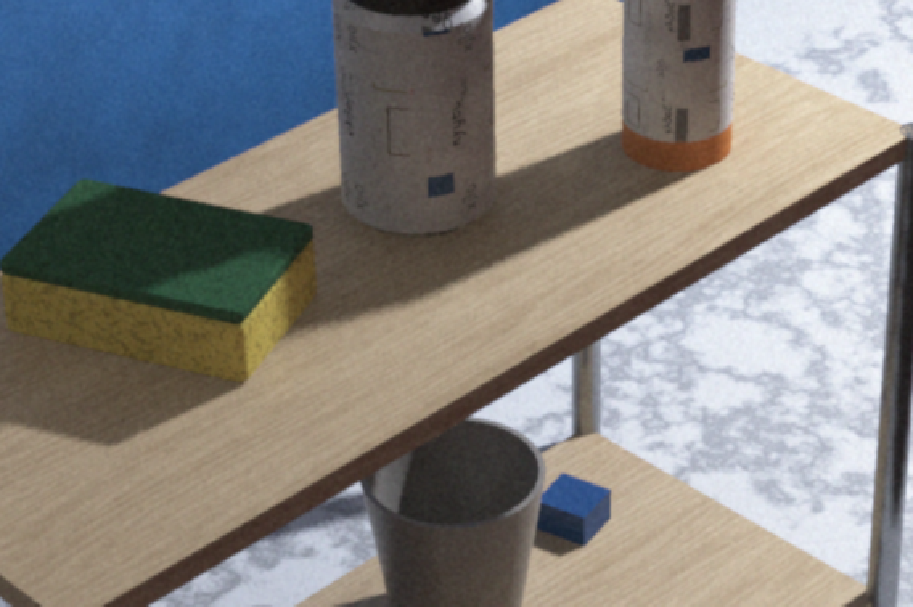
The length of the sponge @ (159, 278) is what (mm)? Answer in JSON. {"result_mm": 119}
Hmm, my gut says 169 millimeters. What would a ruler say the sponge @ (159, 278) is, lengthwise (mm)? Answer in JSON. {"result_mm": 119}
